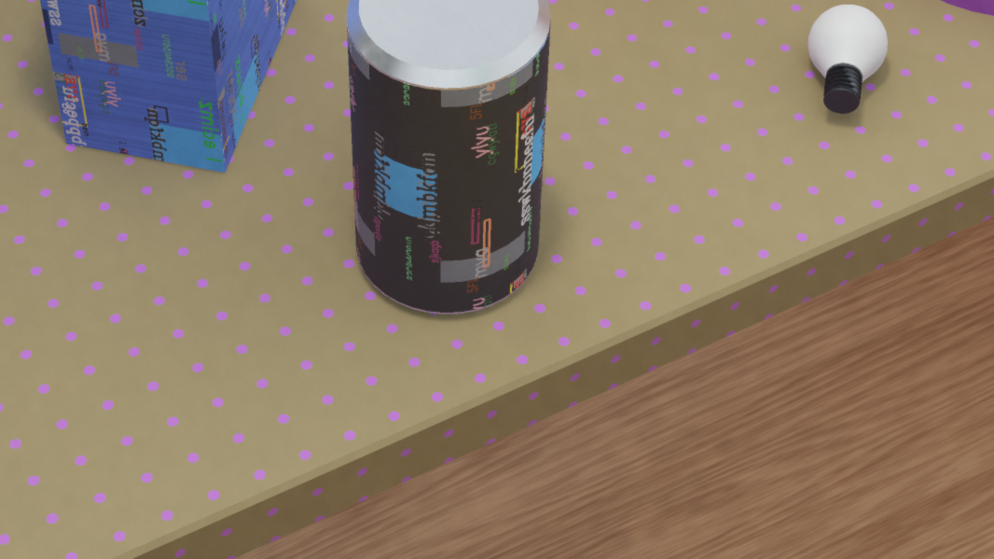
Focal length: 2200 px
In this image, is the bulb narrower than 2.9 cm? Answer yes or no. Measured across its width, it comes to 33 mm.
No
